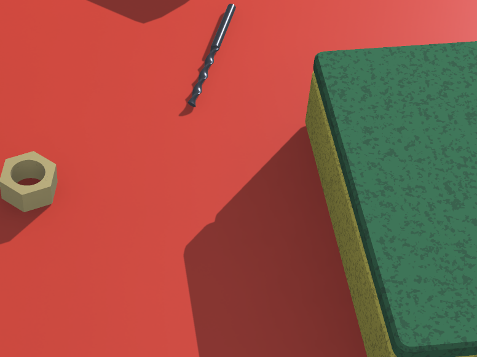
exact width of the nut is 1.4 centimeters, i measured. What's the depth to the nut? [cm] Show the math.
Physical span ~ 1.4 cm, as given
Opposite edges: (0, 189), (56, 173)
Span in pixels = sqrt((56 - 0)**2 + (189 - 173)**2) = 58 px
Focal length ~ 1200 px
Distance = focal length * physical span / span in pixels = 1200 * 1.4 / 58 = 29.0 cm
